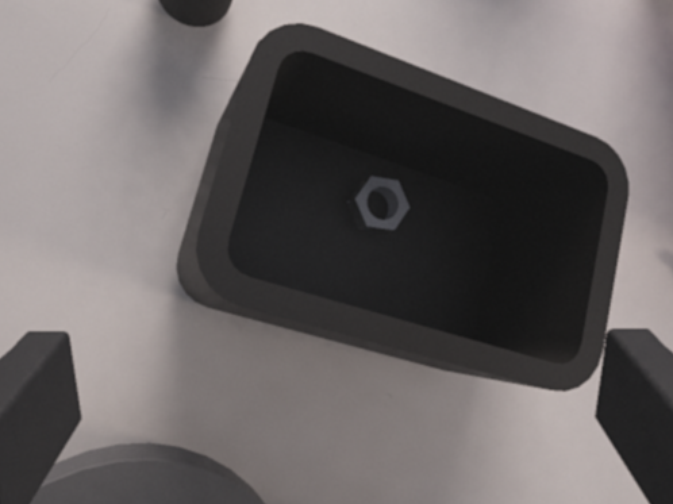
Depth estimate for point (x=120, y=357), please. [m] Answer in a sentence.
That's 0.193 m.

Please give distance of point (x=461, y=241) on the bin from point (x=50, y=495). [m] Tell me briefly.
Just about 0.143 m.

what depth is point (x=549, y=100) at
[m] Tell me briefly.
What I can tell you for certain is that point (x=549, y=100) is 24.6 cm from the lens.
0.246 m from the camera.

